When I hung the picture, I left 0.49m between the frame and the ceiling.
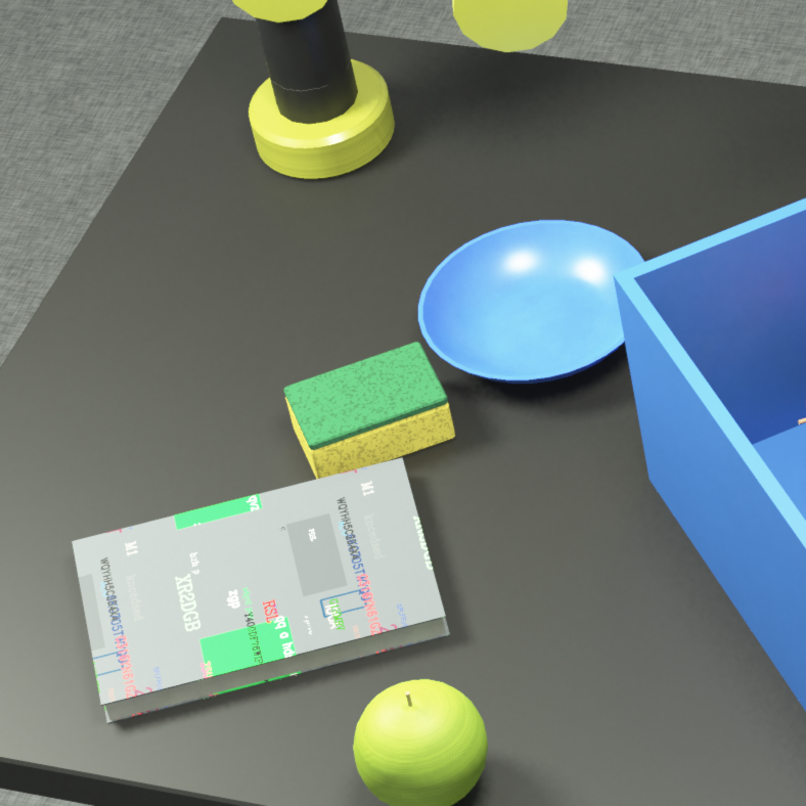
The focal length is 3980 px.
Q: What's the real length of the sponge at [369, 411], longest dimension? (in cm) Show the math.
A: Distance ≈ 246.6 cm
Opposite edges: (297, 437), (442, 387)
Apparent size = √((442 - 297)² + (437 - 387)²) = 153 px
Real size = distance × apparent size / focal length = 246.6 × 153 / 3980 = 9.5 cm
